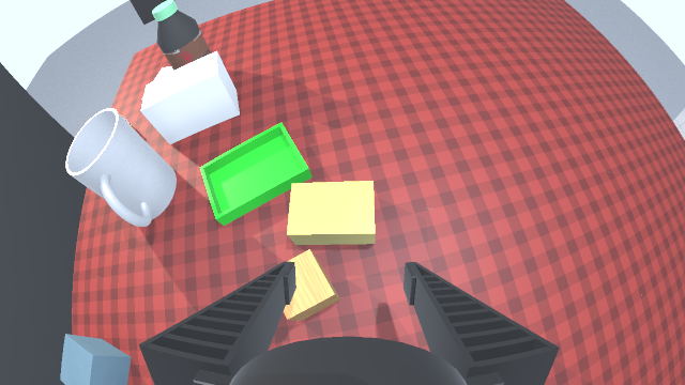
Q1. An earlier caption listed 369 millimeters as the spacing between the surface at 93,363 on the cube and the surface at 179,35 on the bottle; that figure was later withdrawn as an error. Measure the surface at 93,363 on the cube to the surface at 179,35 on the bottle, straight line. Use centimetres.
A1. Roughly 35.3 centimeters

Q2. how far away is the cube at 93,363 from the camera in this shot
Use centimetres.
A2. Roughly 15.8 centimeters

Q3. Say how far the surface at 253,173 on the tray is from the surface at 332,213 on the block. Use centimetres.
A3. Roughly 10.3 centimeters

